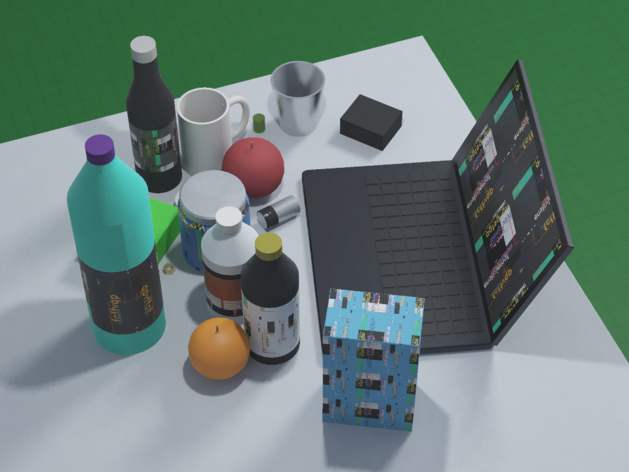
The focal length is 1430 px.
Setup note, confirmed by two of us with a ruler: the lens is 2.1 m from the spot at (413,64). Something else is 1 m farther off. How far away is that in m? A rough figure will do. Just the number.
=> 3.1
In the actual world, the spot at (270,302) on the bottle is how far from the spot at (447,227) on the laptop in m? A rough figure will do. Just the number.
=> 0.3
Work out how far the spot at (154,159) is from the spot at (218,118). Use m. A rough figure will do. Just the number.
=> 0.1
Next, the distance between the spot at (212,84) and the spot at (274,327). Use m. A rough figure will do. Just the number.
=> 1.8
